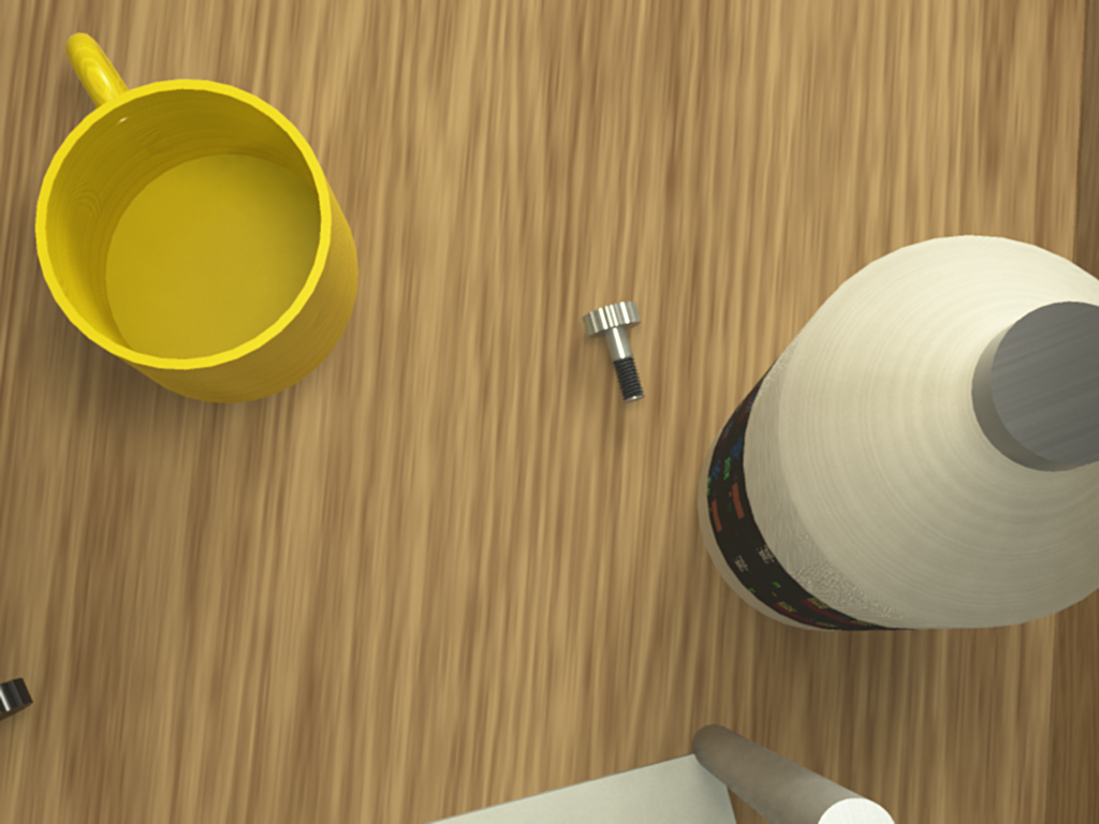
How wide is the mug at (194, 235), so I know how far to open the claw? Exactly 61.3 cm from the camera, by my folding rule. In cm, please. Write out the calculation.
Distance from the camera = 61.3 cm (your figure)
Edge pixels: (43, 182), (356, 293)
Apparent size = √((356 - 43)² + (293 - 182)²) = 332 px
Focal length ≈ 1900 px
True size = distance from the camera × apparent size / focal length = 61.3 × 332 / 1900 = 10.7 cm
